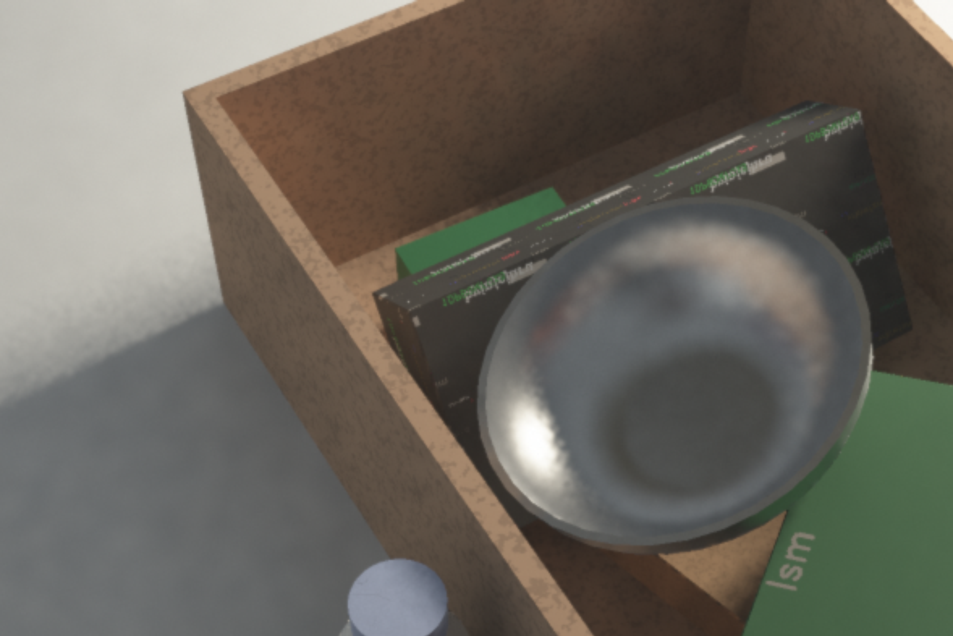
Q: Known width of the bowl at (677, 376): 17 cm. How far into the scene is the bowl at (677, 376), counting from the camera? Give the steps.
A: True span = 17.0 cm (given)
Edge pixels: (493, 468), (859, 285)
Apparent span = √((859 − 493)² + (468 − 285)²) = 409 px
Focal length ≈ 1940 px
Distance = focal length × true span / apparent span = 1940 × 17.0 / 409 = 80.6 cm
